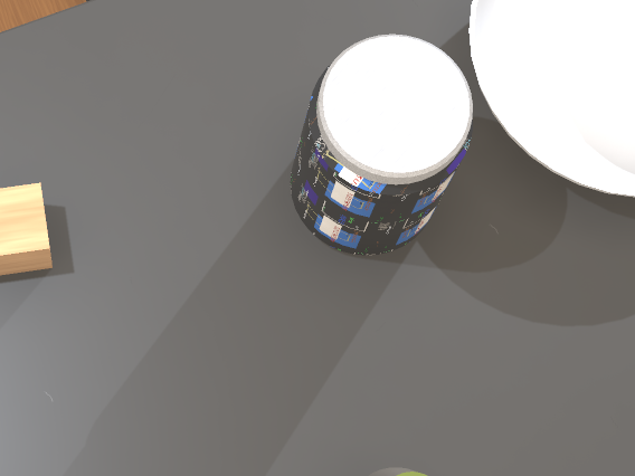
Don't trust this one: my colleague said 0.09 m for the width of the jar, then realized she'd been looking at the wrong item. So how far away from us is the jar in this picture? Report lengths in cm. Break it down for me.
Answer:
True size ≈ 8.3 cm
Edge pixels: (307, 108), (451, 180)
Size in the image = √((451 − 307)² + (180 − 108)²) = 161 px
Focal length ≈ 1780 px
Distance = focal length × true size / size in the image = 1780 × 8.3 / 161 = 91.8 cm
